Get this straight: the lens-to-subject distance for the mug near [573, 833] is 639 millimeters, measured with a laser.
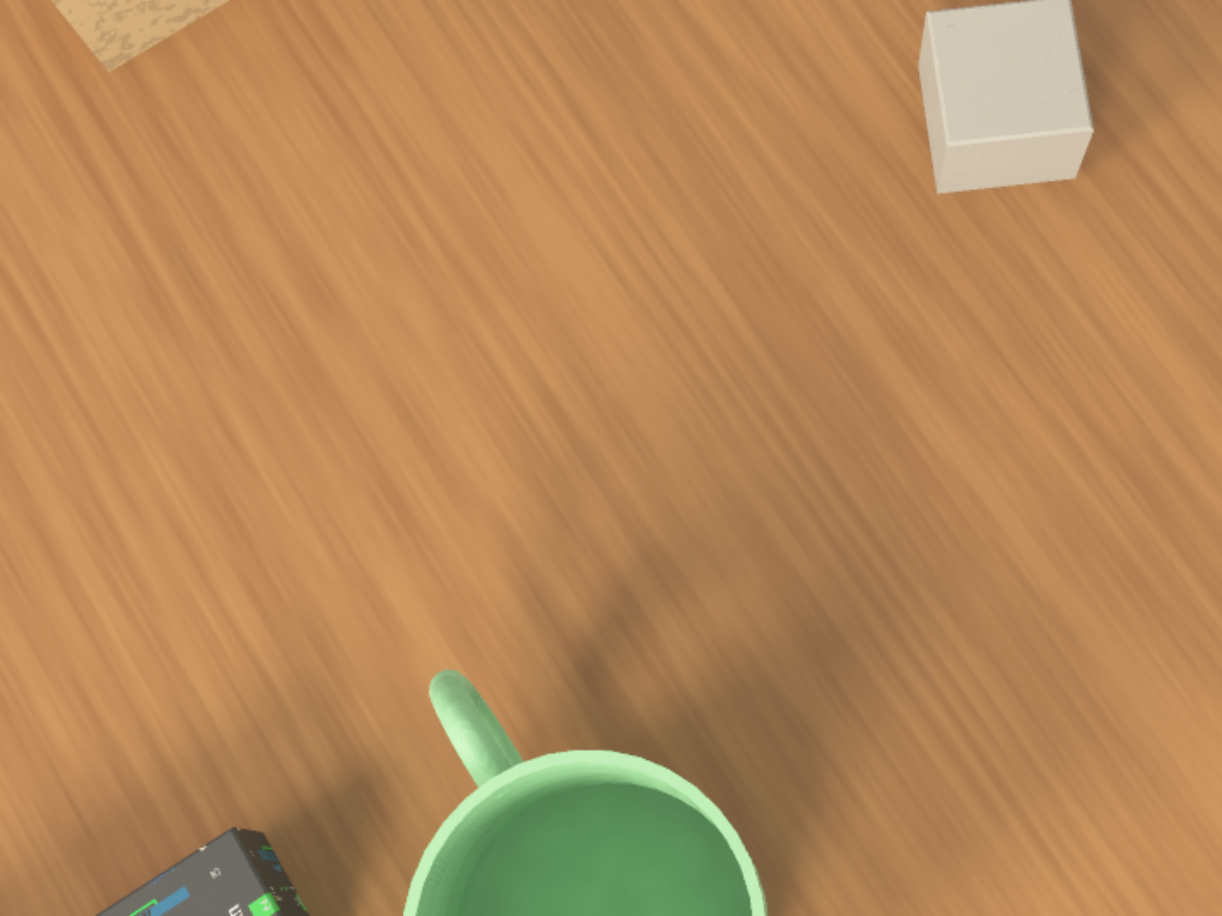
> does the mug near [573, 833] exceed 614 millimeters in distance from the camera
yes
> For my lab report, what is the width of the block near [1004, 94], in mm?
52 millimeters
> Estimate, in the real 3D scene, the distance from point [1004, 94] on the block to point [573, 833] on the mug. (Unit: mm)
268 millimeters
